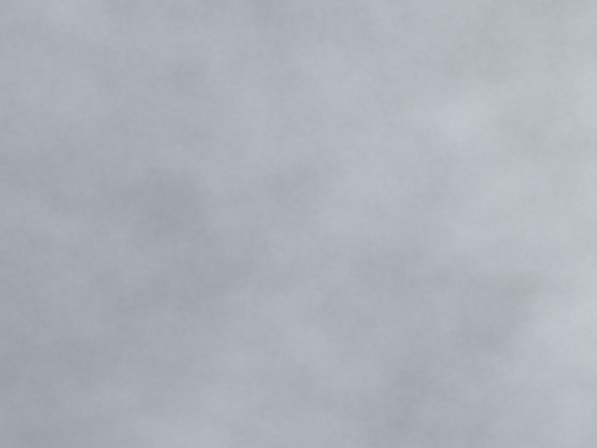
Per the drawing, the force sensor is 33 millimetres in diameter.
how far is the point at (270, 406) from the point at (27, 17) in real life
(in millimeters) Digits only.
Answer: 121
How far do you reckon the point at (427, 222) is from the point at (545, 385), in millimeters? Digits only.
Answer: 61
